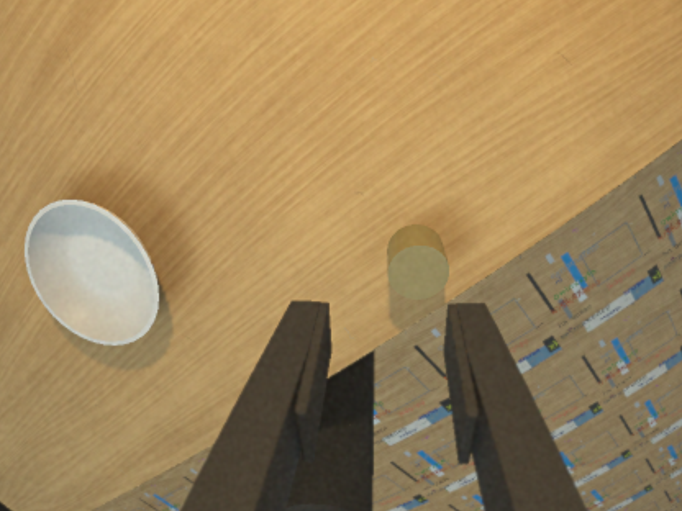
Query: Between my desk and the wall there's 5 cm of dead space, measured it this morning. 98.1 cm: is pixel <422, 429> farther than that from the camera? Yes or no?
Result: Yes.
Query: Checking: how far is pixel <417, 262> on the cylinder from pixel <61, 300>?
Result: About 23 cm, straight-line.
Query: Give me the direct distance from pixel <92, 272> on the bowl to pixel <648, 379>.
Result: They're about 167.3 cm apart.
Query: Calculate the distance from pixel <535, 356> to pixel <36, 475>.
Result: Around 130.5 cm.
